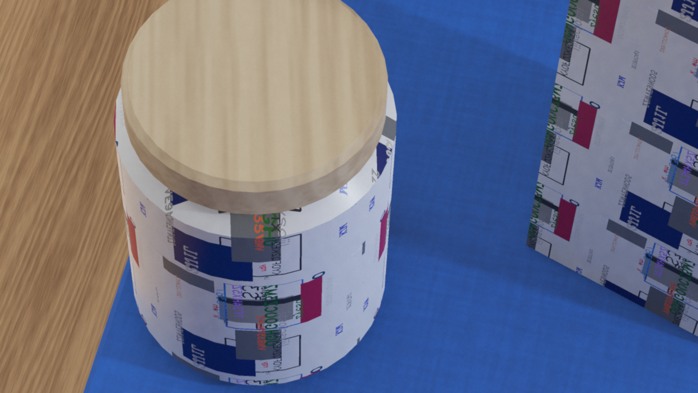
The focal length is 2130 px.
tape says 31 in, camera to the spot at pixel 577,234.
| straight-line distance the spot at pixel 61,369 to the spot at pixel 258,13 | 43 in. |
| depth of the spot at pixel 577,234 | 31 in. |
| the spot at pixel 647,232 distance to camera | 30 in. |
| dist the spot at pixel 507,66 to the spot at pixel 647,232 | 5 in. |
